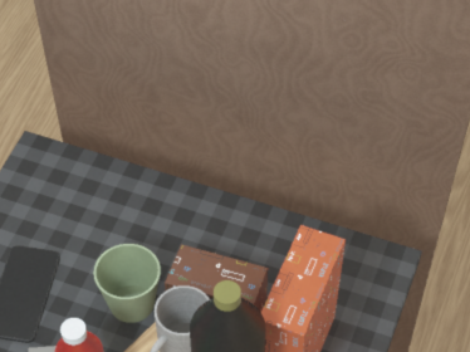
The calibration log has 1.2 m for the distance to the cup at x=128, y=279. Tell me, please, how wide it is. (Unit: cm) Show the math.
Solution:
Depth ≈ 120.0 cm (given)
Edges: (97, 283), (157, 283)
Apparent span = 157 - 97 = 60 px
Focal length ≈ 1120 px
Real span = depth · apparent span / focal length = 120.0 · 60 / 1120 = 6.4 cm
